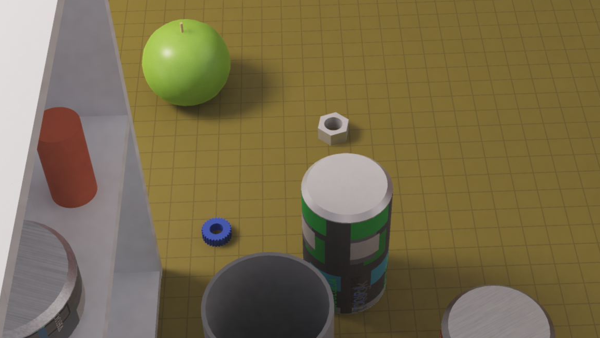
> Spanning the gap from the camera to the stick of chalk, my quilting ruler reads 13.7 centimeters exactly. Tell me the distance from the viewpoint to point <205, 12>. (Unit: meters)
1.06 metres.
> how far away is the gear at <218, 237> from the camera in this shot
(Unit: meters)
0.855 metres.
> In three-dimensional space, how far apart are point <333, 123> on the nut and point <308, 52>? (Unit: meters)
0.106 metres.
